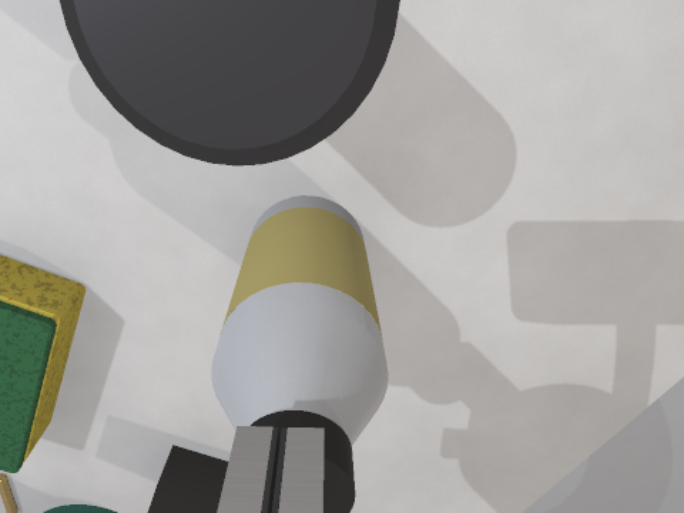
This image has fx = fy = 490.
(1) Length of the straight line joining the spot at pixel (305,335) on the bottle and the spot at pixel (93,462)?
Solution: 24.3 centimeters.
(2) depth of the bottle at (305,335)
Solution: 13.8 centimeters.
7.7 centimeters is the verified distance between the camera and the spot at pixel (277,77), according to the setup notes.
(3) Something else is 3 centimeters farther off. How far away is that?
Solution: 10.7 centimeters.
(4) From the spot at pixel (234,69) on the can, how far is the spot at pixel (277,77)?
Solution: 0.7 centimeters.
